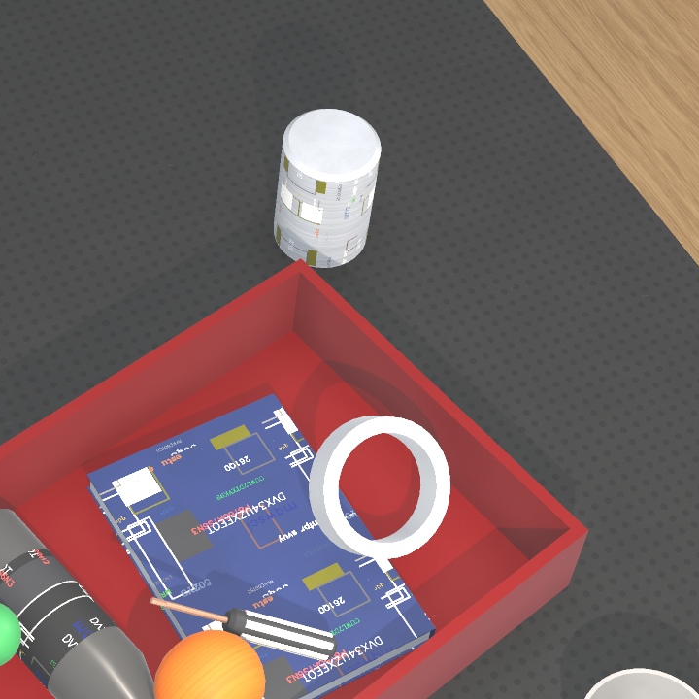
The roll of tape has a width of 0.1 m.
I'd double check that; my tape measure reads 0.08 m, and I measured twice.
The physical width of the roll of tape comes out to 0.08 m.
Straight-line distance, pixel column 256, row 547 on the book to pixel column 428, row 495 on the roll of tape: 0.1 m.
